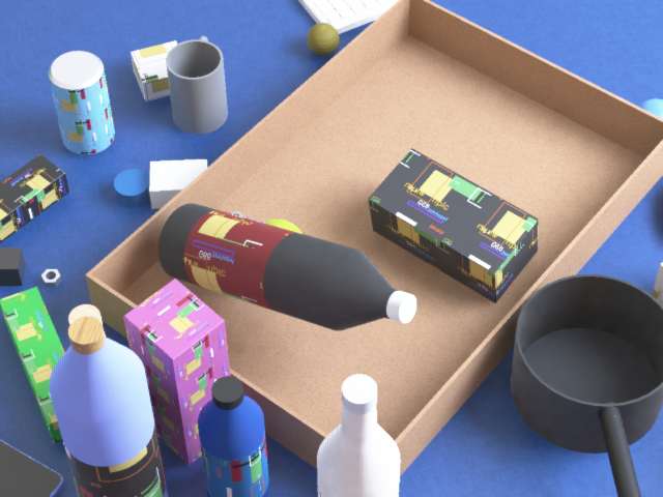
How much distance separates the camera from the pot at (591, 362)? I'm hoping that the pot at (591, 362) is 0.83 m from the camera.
1.62 m.

